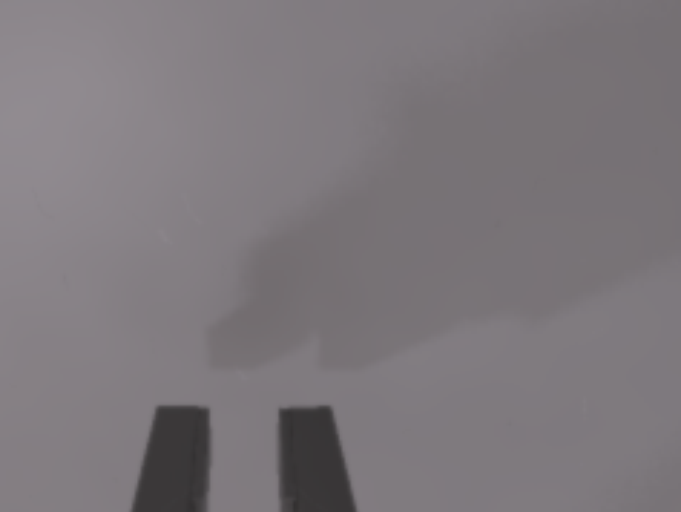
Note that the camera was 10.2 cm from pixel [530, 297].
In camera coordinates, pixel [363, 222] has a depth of 9.1 cm.
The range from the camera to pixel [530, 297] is 10.2 cm.
